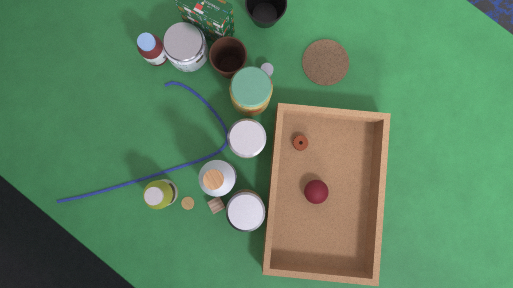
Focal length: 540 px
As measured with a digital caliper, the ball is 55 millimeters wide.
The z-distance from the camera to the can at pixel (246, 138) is 1163 millimeters.
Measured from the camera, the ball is 1245 millimeters away.
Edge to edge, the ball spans 55 millimeters.
